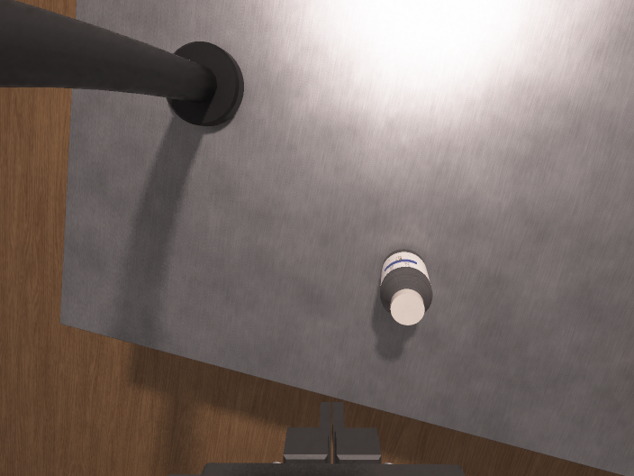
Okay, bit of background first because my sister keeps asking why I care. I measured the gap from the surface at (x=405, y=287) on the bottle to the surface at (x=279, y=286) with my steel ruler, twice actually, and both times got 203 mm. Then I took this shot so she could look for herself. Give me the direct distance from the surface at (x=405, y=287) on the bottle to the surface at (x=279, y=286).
203 mm.
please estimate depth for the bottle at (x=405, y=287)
431 mm.
